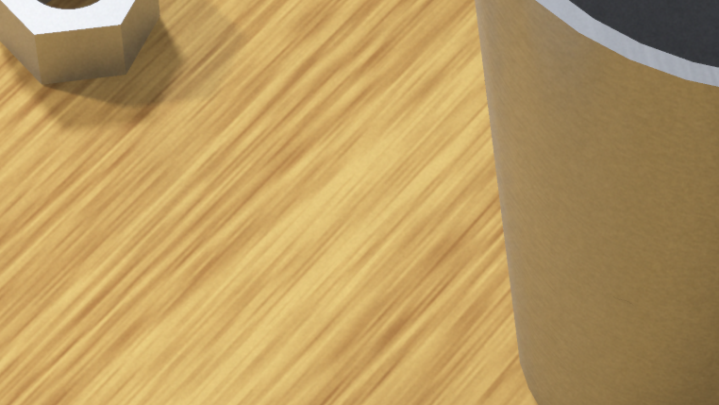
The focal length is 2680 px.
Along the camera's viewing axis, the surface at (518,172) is 37.5 cm out.
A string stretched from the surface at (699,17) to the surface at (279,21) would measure 9 cm.
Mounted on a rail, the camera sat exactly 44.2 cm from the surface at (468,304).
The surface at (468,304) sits 44.2 cm from the camera.
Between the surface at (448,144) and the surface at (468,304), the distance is 3.4 cm.
